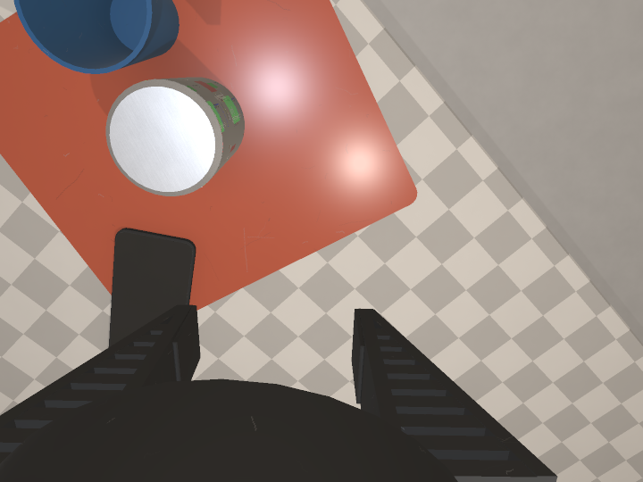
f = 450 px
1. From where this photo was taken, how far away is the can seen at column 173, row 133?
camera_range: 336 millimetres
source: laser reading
336 millimetres
